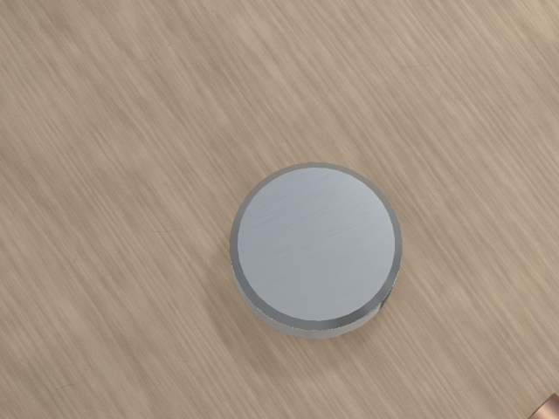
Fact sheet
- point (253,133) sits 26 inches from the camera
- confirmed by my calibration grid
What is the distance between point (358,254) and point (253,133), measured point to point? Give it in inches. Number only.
3.1
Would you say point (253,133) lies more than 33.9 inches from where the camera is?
Nope.
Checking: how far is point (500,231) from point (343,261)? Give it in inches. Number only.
2.9
